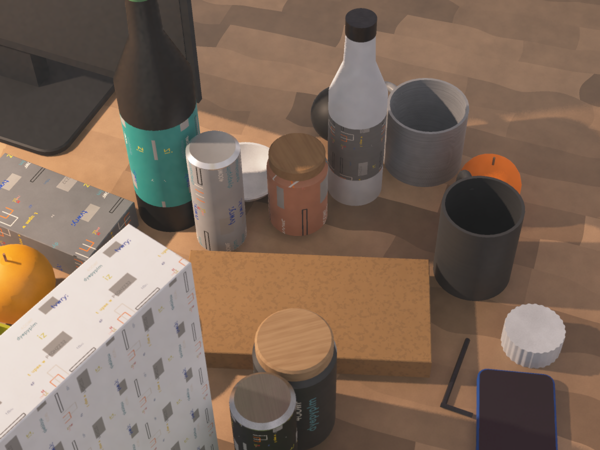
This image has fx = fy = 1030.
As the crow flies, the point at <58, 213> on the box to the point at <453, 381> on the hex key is 43.7 centimeters.
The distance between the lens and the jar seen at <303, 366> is 83.8 centimeters.
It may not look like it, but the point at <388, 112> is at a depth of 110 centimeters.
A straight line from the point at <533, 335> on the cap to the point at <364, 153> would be 25 centimeters long.
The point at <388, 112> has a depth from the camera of 110 centimeters.
